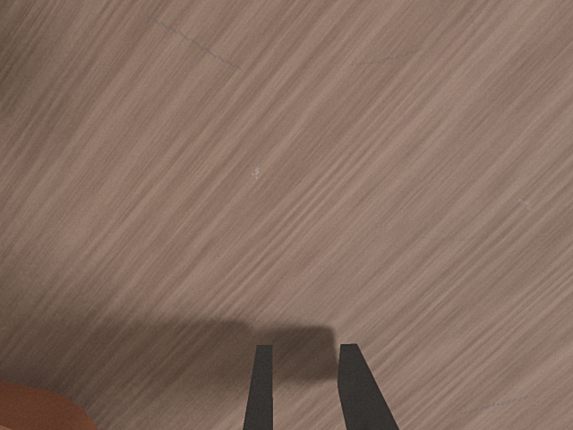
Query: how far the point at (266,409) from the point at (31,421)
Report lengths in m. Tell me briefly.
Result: ~0.082 m
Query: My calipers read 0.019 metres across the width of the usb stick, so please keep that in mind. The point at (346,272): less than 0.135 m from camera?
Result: yes
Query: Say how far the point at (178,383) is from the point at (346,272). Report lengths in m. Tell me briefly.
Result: About 0.064 m, straight-line.
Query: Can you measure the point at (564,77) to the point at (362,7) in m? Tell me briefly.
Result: Around 0.054 m, point to point.
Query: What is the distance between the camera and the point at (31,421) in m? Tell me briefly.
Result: I'd estimate 0.101 m.
